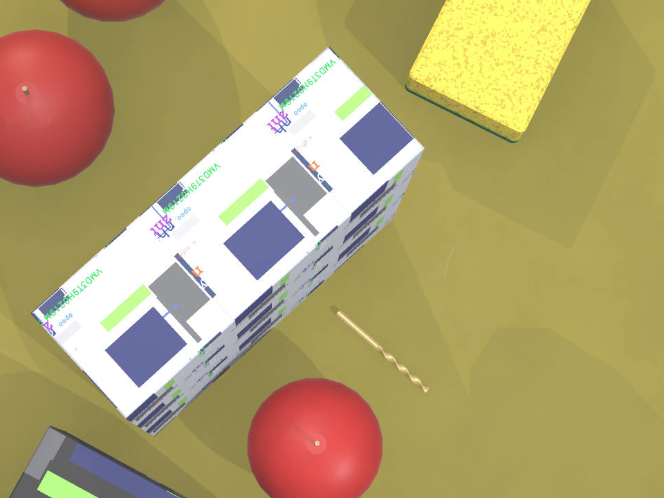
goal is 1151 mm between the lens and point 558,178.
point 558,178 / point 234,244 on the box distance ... 279 mm
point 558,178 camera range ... 1043 mm
